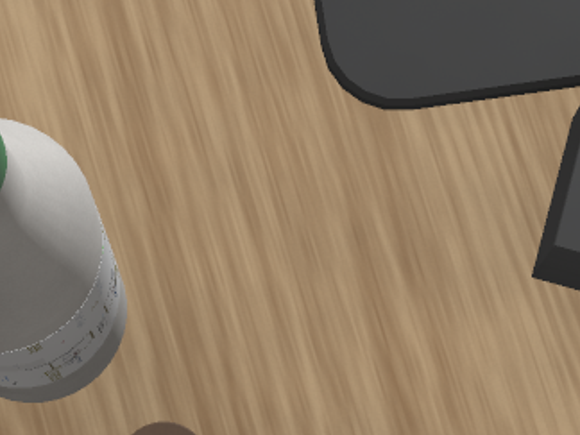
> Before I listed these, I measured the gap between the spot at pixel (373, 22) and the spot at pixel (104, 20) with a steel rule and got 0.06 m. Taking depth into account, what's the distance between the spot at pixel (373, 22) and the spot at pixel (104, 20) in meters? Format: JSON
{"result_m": 0.06}
